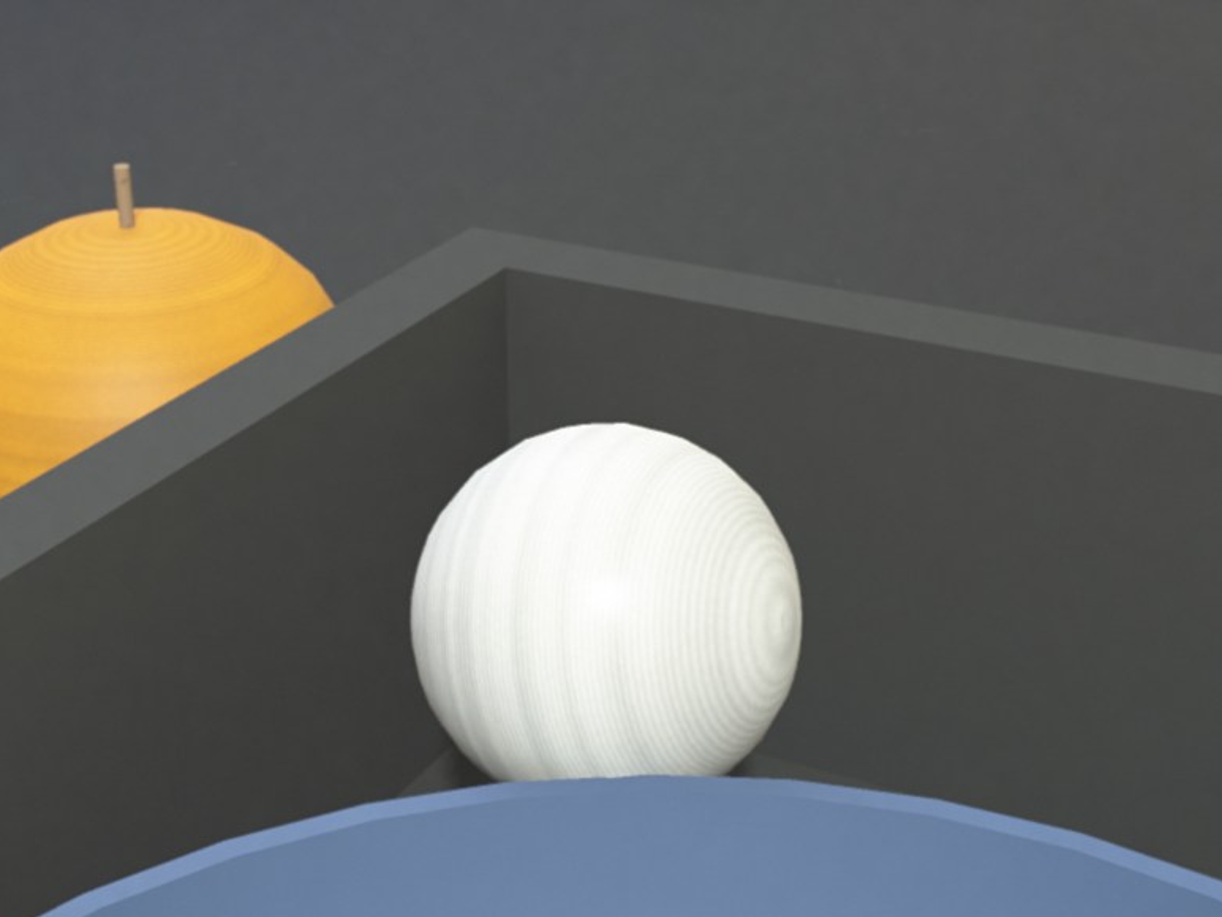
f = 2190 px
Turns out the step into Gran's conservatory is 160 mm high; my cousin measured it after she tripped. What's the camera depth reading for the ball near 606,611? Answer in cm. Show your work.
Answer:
Physical span ≈ 4.1 cm
Opposite edges: (411, 606), (799, 597)
Span in the image = √((799 − 411)² + (606 − 597)²) = 388 px
Depth = focal length × physical span / span in the image = 2190 × 4.1 / 388 = 23.1 cm
